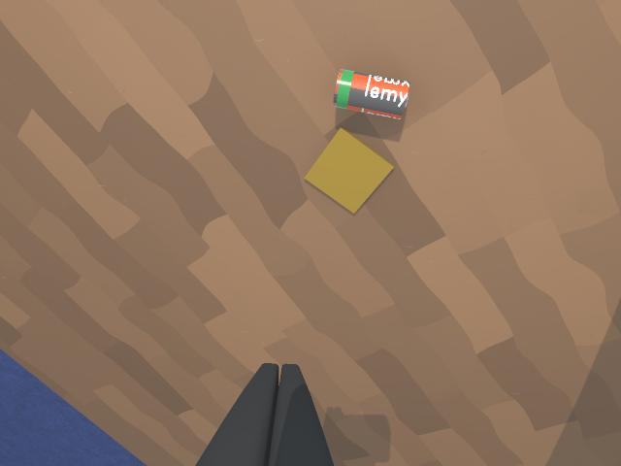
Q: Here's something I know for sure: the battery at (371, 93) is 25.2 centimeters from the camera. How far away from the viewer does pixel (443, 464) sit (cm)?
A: 45.1 centimeters.
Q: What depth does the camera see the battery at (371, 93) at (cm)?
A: 25.2 centimeters.
